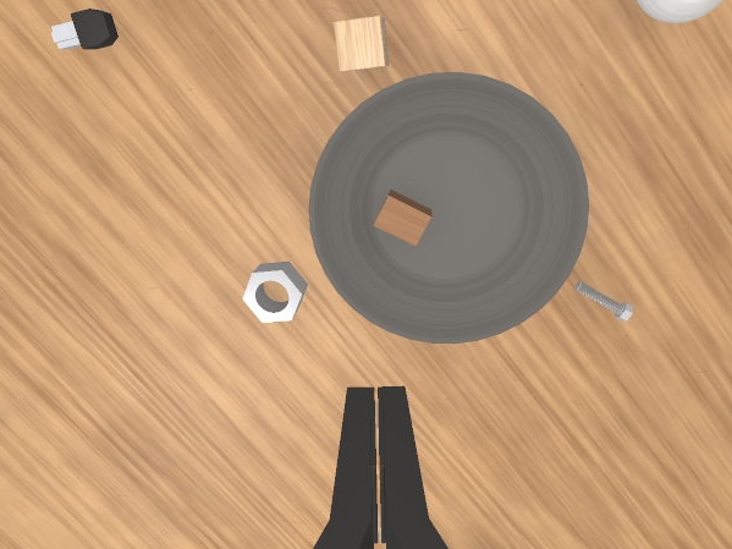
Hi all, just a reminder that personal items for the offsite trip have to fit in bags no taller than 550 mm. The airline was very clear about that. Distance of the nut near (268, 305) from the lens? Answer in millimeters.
359
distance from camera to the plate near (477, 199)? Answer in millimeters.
326
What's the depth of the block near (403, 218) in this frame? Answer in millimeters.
318
